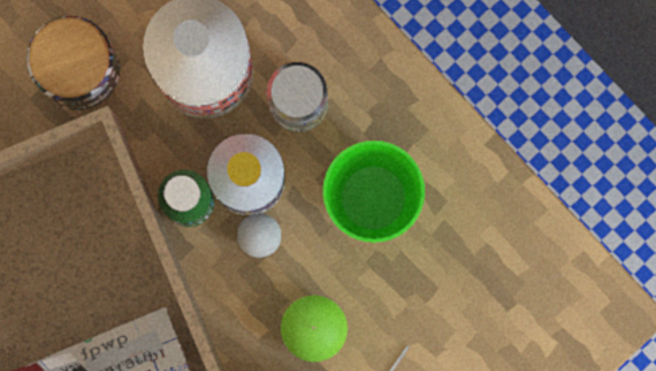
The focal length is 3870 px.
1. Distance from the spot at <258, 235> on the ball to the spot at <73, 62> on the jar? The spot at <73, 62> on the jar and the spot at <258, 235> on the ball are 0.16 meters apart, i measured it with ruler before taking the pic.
0.16 meters.
